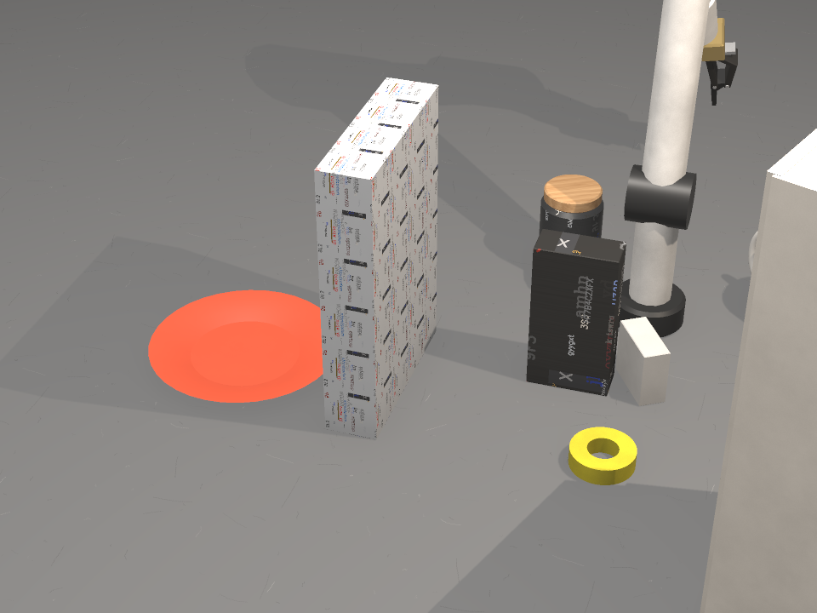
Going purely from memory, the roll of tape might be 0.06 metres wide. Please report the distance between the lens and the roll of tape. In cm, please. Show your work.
Physical size ≈ 6.6 cm
Edges: (568, 453), (636, 459)
Size in the image = √((636 − 568)² + (459 − 453)²) = 68 px
Focal length ≈ 1510 px
Depth = focal length × physical size ÷ size in the image = 1510 × 6.6 ÷ 68 = 146.6 cm
